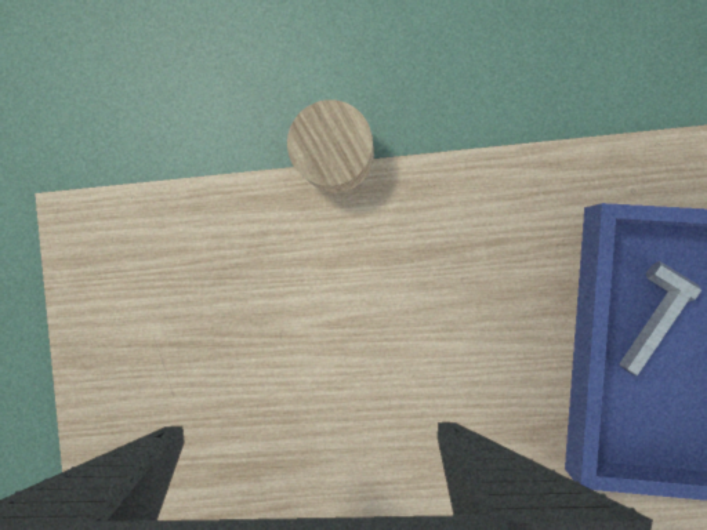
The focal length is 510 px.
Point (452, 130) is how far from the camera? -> roughly 24.1 cm
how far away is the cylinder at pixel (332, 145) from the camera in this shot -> roughly 21.7 cm
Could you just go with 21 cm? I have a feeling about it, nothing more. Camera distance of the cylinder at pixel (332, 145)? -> roughly 21.7 cm
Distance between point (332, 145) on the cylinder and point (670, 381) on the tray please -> roughly 18.4 cm
